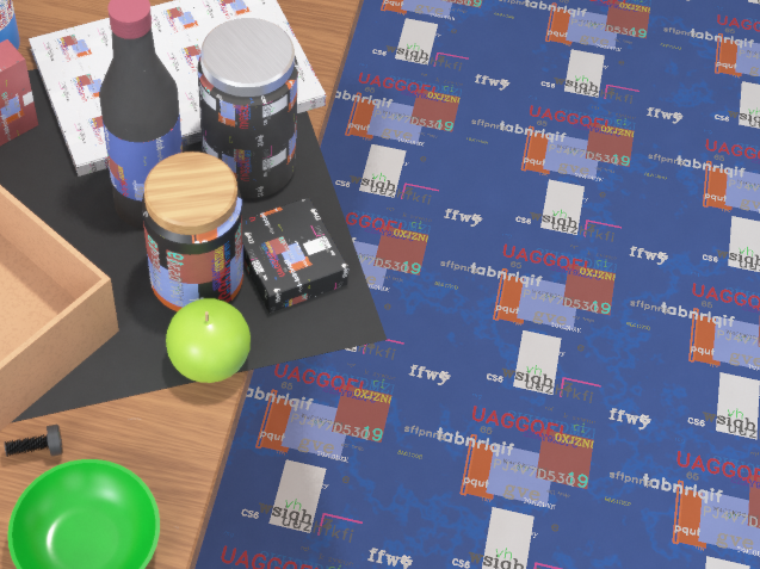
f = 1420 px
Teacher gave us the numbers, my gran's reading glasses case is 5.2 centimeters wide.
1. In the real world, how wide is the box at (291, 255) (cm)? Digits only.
7.4
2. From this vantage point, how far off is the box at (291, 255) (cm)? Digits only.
112.9
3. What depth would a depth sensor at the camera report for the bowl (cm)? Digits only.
101.9
